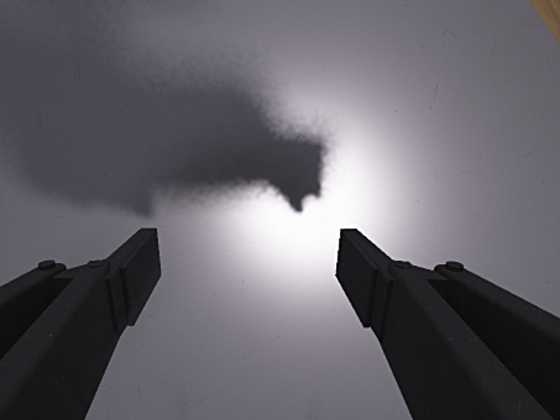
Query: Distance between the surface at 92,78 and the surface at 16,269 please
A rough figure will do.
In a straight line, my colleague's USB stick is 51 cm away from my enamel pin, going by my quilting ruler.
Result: About 13 cm apart.
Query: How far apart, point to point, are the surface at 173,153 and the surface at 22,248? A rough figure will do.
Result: About 11 cm, straight-line.
